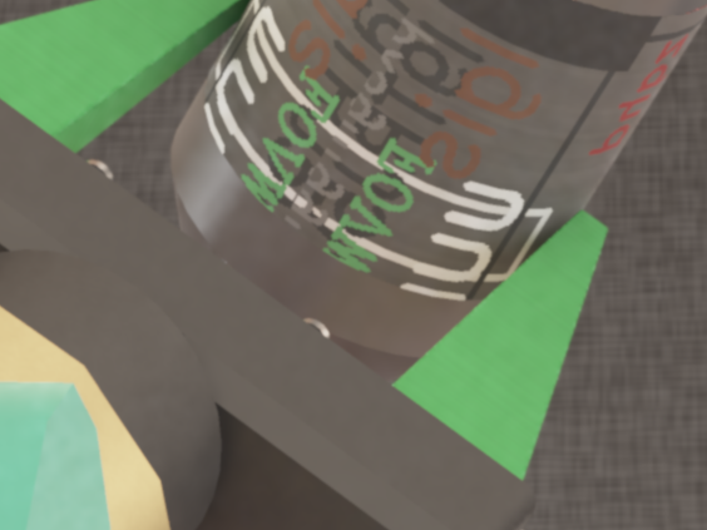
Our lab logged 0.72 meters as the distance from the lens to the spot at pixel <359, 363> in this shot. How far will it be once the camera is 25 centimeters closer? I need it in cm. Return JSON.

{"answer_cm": 47}

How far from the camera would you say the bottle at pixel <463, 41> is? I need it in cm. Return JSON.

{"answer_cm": 76.7}

